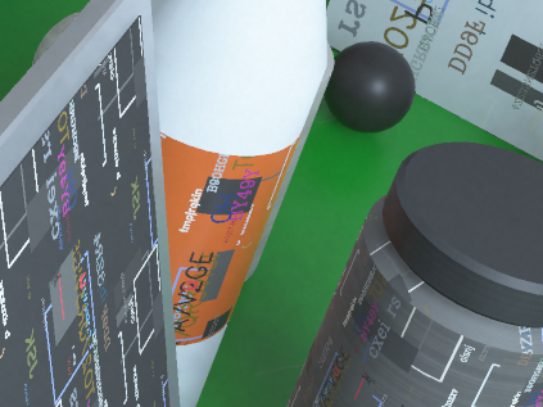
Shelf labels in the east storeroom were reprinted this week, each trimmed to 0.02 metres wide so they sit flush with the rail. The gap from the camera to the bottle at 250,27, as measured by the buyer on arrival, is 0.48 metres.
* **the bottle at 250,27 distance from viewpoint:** 0.48 metres
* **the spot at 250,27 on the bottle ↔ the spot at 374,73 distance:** 0.25 metres
